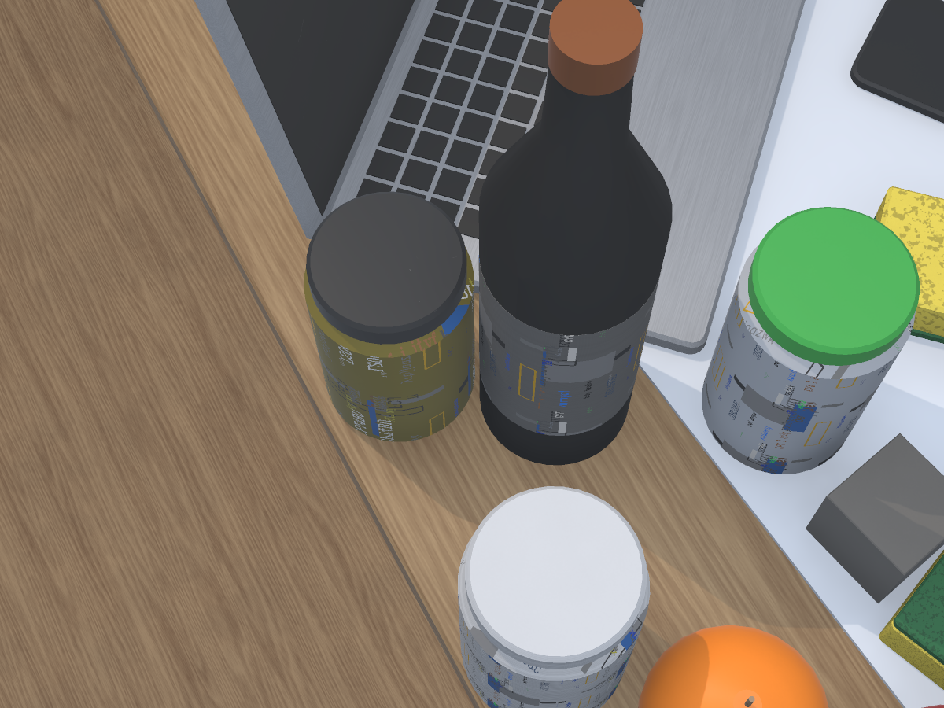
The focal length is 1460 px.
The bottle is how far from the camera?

54.4 centimeters

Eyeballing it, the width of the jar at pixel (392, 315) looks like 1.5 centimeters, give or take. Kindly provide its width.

7.3 centimeters

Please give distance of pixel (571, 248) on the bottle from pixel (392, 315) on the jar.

10.7 centimeters

